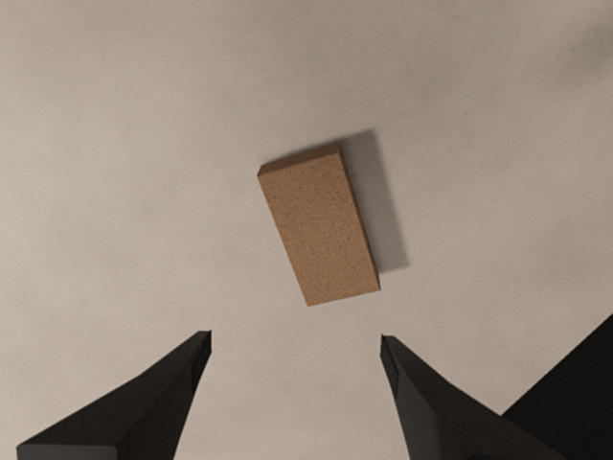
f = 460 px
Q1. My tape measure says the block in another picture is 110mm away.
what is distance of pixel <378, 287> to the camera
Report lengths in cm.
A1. 29.8

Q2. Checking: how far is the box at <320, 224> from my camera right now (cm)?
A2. 28

